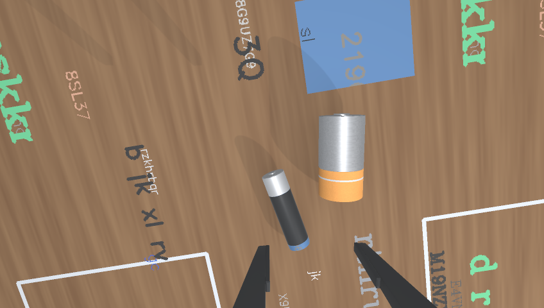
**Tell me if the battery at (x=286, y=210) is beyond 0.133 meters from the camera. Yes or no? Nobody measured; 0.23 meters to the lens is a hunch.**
Yes

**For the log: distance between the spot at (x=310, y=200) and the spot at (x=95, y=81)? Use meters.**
The distance is about 0.195 meters.

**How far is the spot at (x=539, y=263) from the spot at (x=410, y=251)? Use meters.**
About 0.117 meters.

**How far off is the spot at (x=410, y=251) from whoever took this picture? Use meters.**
About 0.224 meters from the camera.

